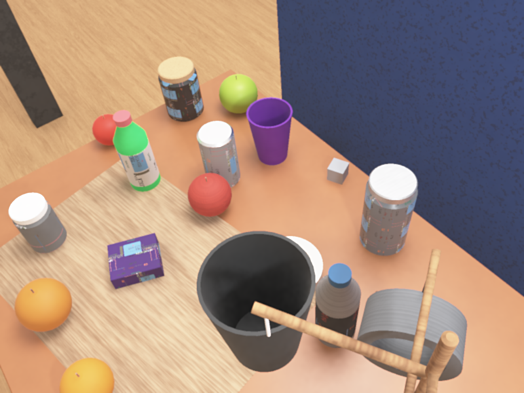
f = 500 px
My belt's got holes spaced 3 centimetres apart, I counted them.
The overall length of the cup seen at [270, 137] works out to 13 centimetres.
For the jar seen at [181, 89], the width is 8 centimetres.
